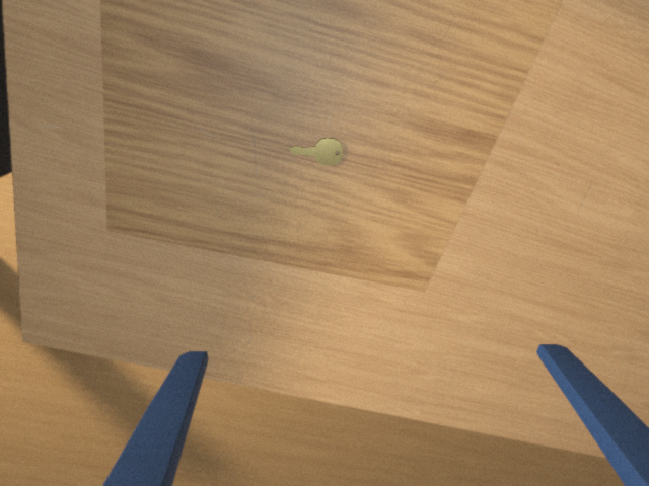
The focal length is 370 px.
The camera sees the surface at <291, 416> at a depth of 174.8 cm.
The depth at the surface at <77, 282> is 39.1 cm.
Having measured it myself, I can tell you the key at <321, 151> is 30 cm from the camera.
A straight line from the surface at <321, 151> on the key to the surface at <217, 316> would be 20.3 cm long.
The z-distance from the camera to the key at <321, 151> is 30 cm.
